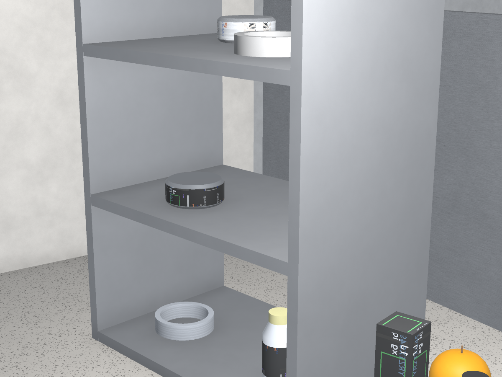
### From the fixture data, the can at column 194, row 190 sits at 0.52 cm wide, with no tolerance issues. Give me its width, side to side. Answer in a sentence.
0.52 cm can't be right. It looks like about 8.3 cm.

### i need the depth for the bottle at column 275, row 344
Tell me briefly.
Somewhere near 110.4 cm.

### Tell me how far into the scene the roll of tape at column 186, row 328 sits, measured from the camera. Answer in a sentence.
It's roughly 126 cm from the lens.

